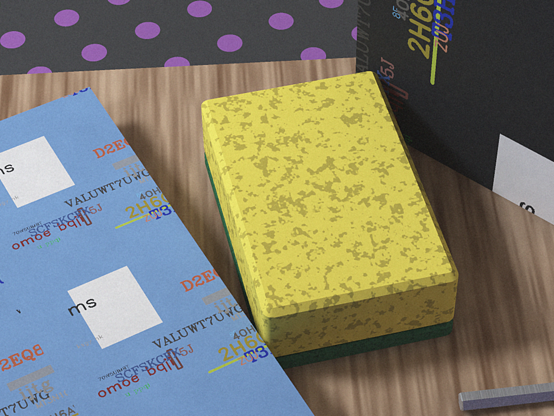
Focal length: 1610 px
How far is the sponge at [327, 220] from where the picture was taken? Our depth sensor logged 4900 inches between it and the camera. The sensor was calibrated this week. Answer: 4900 inches can't be right. It looks like about 19.2 inches.
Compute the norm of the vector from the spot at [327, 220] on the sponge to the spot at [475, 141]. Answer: Somewhere around 2.6 inches.
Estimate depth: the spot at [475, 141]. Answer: Maybe 20.6 inches.
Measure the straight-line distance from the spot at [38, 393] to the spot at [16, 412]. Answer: Around 0.3 inches.
